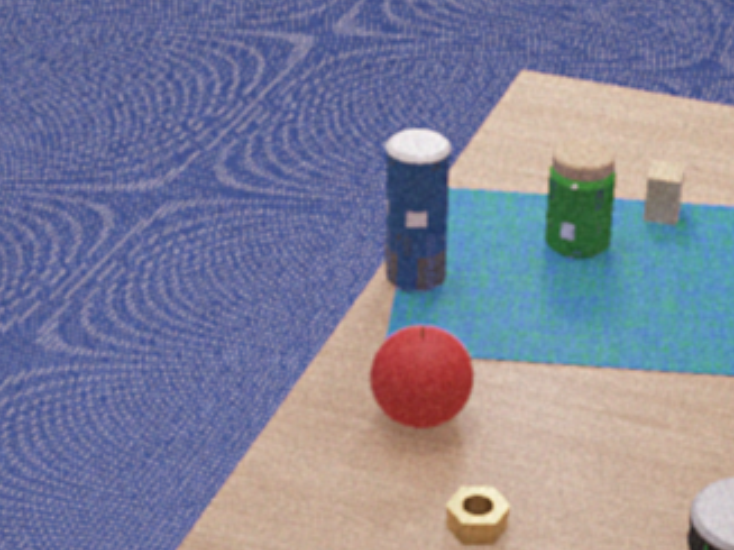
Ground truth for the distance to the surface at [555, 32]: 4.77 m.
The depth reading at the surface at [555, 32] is 4.77 m.
